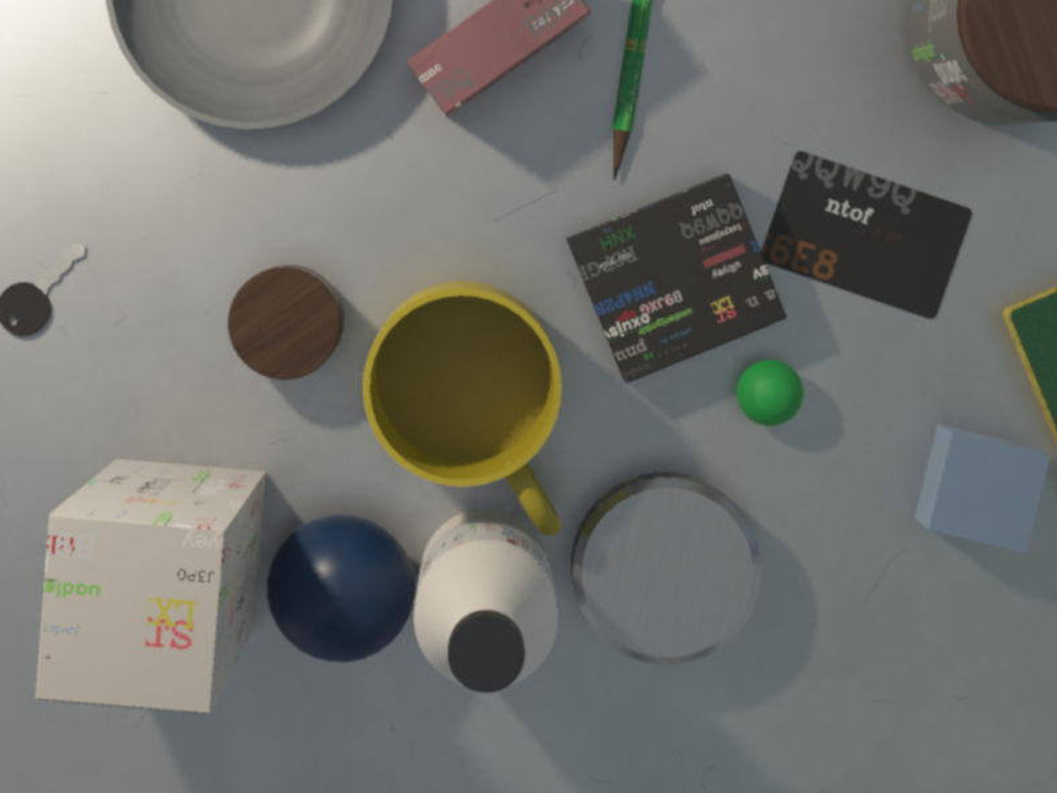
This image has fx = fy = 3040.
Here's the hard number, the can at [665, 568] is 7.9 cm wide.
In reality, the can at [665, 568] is 7.9 cm wide.
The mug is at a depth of 130.2 cm.
